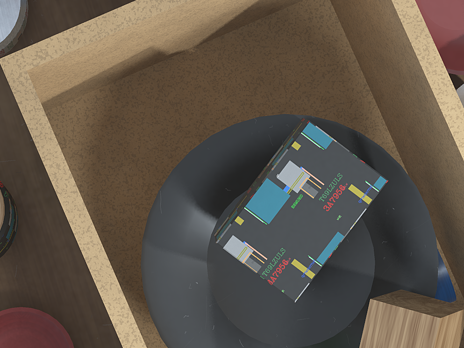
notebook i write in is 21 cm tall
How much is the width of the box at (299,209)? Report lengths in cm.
10
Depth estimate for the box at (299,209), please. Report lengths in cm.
125
